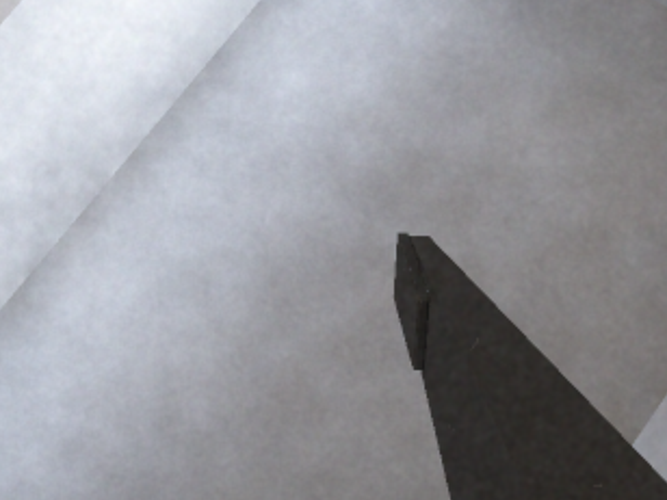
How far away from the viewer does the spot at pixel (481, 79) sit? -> About 25.2 centimeters.
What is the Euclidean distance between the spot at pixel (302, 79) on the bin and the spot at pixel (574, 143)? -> About 6.5 centimeters.
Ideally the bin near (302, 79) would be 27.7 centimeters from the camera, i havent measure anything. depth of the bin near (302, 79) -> About 25.5 centimeters.
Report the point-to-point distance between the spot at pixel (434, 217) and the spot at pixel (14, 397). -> About 10.4 centimeters.
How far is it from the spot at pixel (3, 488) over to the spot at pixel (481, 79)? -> About 14.5 centimeters.
